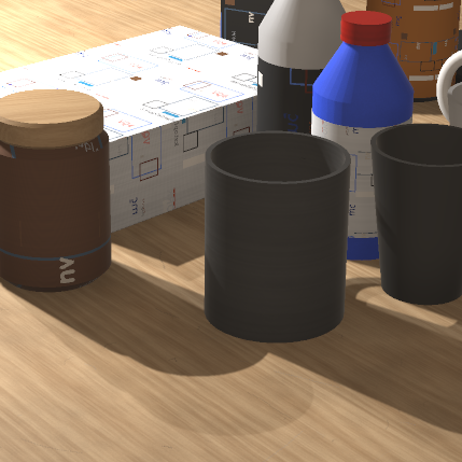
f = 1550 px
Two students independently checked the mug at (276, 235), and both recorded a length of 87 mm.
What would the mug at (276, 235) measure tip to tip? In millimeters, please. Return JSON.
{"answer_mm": 87}
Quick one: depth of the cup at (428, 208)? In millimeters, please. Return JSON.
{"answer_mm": 615}
